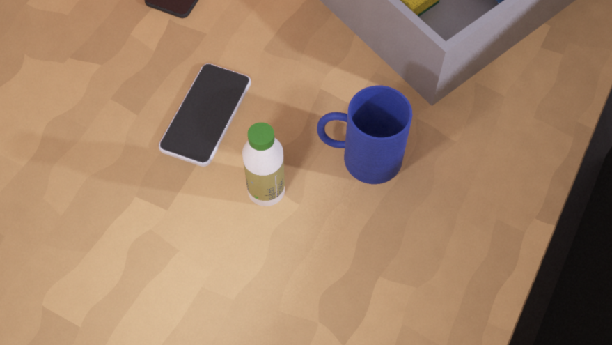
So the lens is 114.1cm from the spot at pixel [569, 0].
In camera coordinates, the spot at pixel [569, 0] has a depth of 114.1cm.
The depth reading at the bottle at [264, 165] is 90.8cm.
